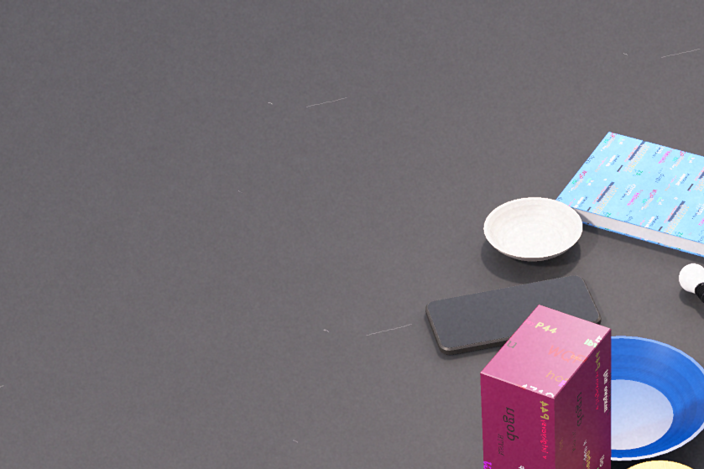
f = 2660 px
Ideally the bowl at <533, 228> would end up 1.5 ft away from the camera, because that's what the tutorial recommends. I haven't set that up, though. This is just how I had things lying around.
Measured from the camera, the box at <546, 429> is 6.7 ft away.
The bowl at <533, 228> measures 0.3 ft across.
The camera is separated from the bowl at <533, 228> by 8 ft.
